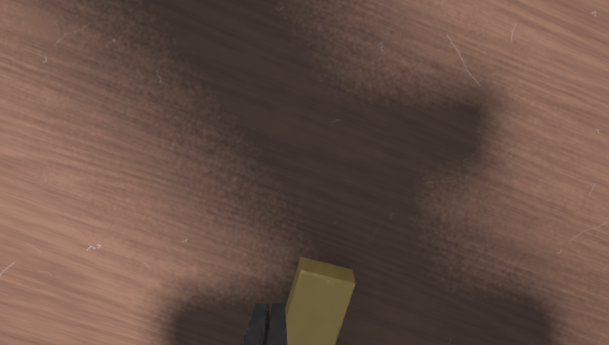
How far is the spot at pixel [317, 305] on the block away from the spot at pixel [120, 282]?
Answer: 94mm.
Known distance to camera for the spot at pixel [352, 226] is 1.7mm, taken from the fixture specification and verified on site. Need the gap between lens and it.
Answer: About 203mm, going by the photo. Is 1.7mm a typo?
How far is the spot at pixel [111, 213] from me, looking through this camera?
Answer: 200mm.
